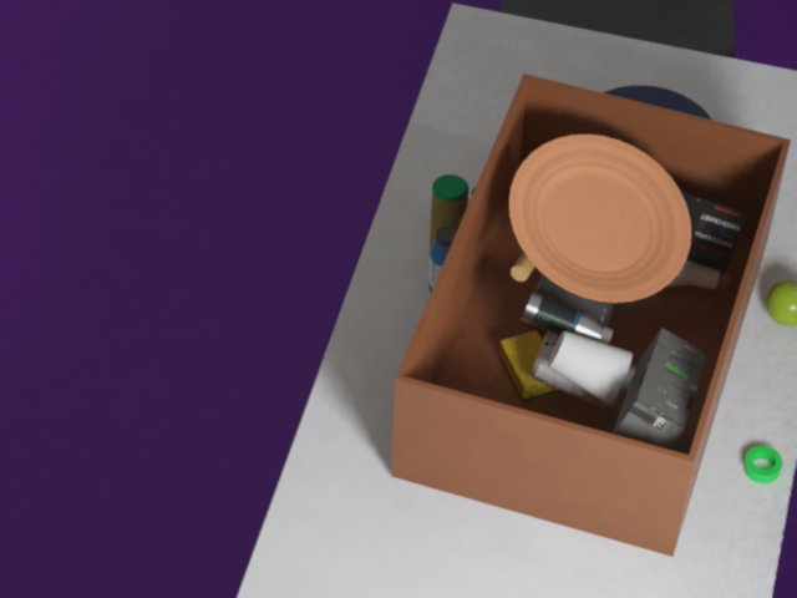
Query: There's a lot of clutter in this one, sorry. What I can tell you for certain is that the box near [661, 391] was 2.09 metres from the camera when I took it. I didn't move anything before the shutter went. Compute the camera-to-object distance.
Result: The camera is 2.09 metres from the box near [661, 391].
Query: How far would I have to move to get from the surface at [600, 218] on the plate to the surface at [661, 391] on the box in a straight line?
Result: It comes to 0.23 metres.
